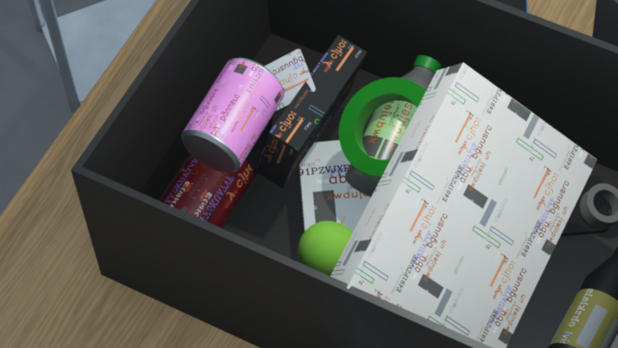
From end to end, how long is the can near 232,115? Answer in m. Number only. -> 0.13
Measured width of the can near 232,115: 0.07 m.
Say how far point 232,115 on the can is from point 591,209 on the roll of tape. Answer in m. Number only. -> 0.41
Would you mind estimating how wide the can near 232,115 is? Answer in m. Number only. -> 0.07
